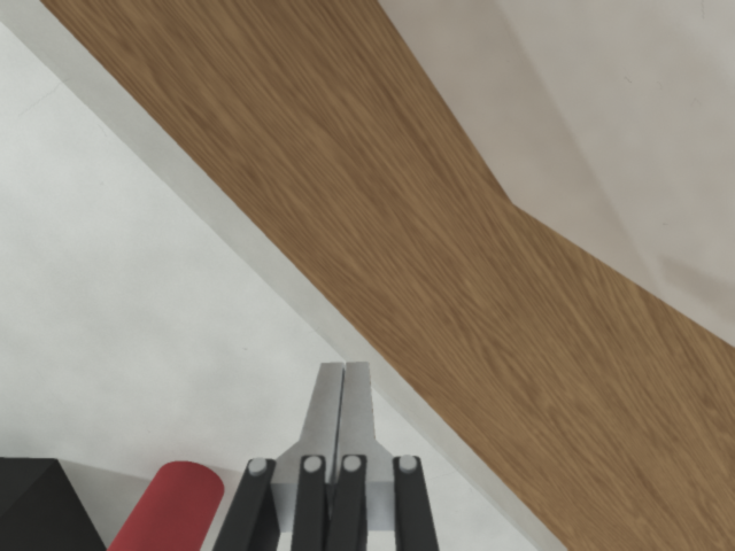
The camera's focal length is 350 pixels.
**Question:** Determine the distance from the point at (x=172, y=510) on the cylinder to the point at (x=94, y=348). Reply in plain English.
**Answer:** Looks like 8.9 cm.

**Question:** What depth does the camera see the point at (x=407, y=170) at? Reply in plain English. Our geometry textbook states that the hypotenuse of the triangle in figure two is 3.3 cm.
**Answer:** The point at (x=407, y=170) sits about 78 cm away.

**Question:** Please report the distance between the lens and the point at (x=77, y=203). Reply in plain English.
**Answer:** That's 13.9 cm.

